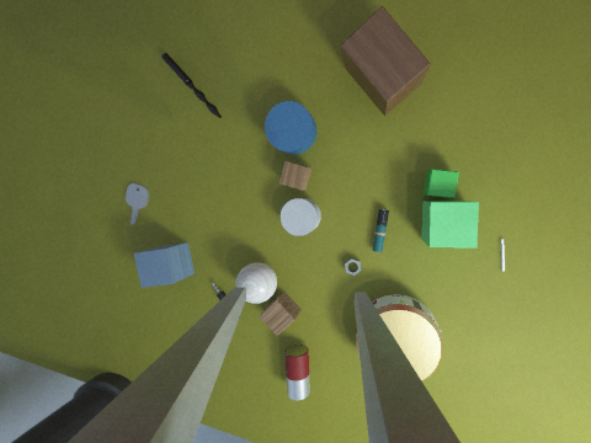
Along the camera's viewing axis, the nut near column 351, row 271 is 11.9 in out.
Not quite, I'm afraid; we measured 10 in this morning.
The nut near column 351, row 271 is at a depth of 10 in.
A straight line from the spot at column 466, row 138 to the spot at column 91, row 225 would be 14.6 in long.
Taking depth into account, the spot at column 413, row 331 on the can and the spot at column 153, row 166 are 11.1 in apart.
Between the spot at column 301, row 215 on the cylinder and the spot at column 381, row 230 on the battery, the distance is 2.7 in.
